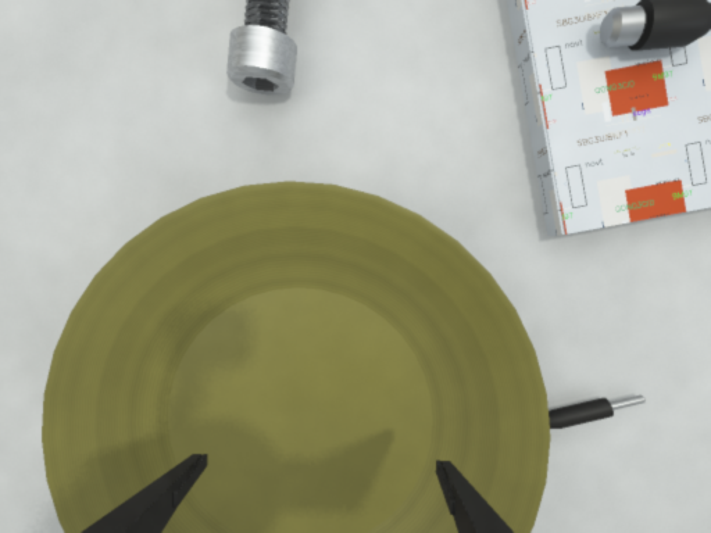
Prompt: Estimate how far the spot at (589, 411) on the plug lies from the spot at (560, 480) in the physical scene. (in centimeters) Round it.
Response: roughly 4 centimetres

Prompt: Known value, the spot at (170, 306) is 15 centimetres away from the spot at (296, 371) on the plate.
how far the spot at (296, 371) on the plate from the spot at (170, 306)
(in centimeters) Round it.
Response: 15 centimetres

